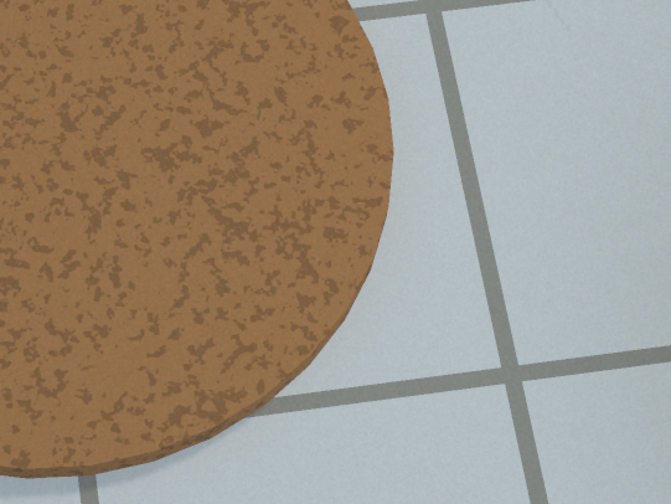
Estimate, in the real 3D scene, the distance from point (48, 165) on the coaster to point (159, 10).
0.029 metres
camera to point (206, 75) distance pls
0.277 metres
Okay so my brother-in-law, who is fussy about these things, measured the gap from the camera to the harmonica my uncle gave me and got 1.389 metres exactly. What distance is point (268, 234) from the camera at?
0.267 metres
